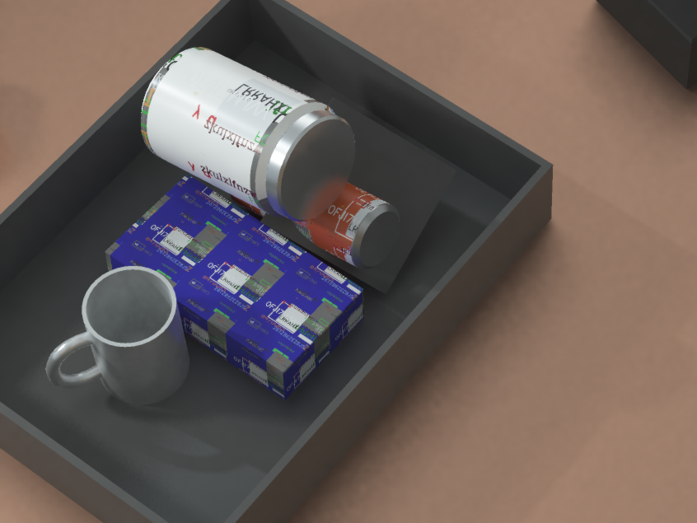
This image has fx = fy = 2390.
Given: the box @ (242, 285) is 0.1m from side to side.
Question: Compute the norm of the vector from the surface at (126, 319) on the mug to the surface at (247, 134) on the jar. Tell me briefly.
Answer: Straight line: 0.18m.

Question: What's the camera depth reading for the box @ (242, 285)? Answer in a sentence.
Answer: That's 1.78m.

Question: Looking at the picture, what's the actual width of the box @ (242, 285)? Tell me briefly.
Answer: Based on your figure, 0.1m.

